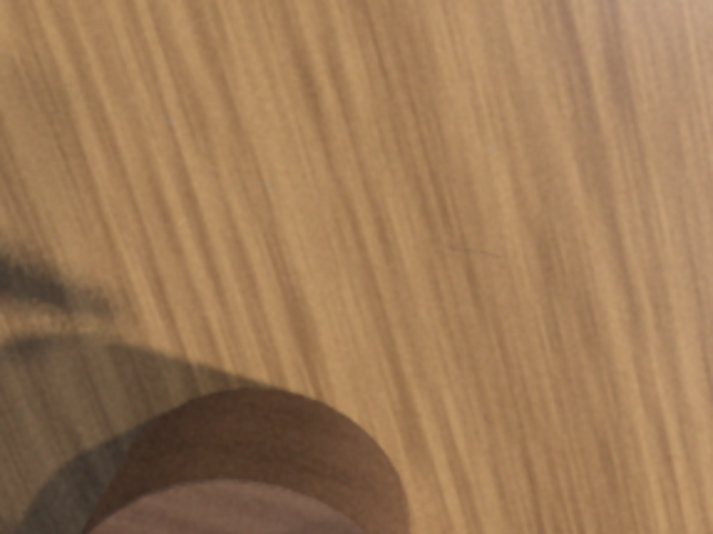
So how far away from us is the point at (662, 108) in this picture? 133mm
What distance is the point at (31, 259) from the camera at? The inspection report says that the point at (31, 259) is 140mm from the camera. 140mm
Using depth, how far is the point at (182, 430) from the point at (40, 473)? 35mm
